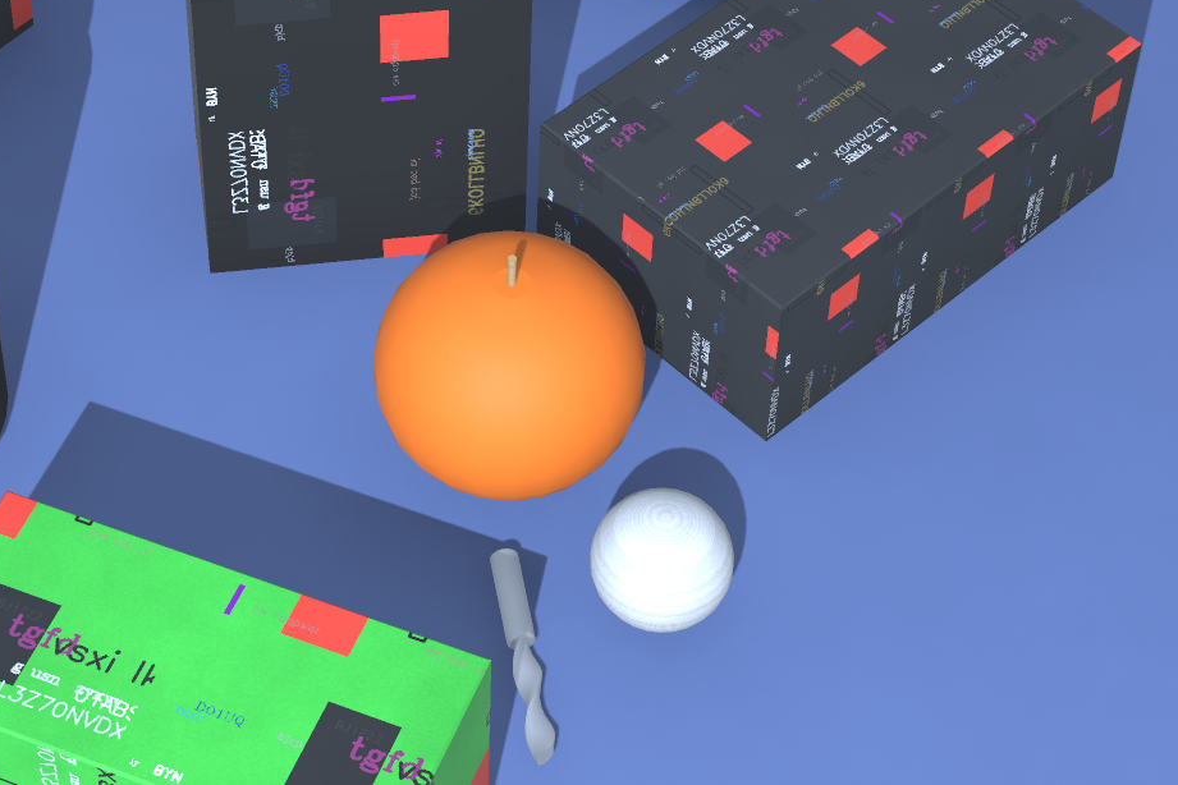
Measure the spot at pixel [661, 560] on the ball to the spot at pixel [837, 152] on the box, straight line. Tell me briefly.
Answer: Around 5.6 inches.
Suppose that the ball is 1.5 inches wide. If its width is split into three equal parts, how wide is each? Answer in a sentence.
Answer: Going by the figure you gave, it's 0.5 inches.
